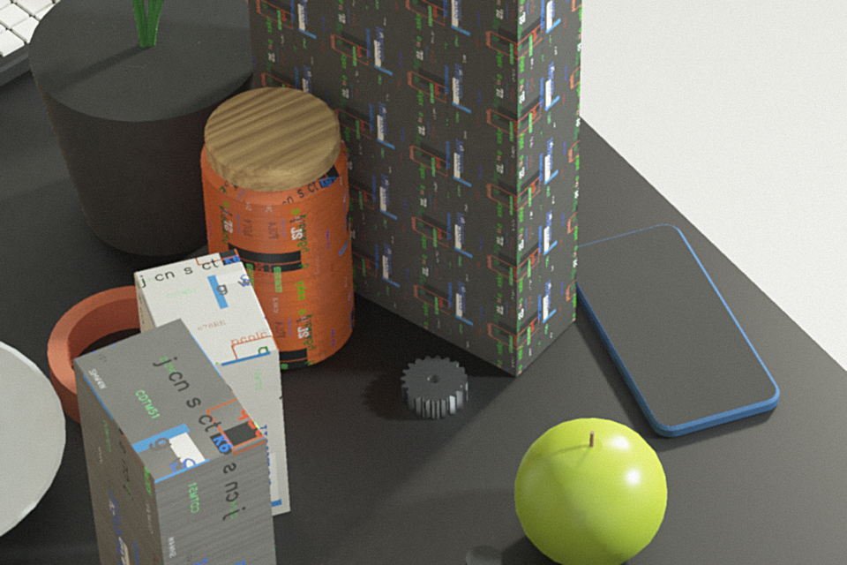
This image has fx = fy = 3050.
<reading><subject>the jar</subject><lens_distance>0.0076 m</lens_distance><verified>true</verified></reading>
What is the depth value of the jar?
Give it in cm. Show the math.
0.0076 m can't be right, so I'll go by the picture.
True size ≈ 7.9 cm
Opposite edges: (208, 231), (349, 224)
Apparent size = sqrt((349 - 208)^2 + (231 - 224)^2) = 141 px
Depth = focal length * true size / apparent size = 3050 * 7.9 / 141 = 170.9 cm
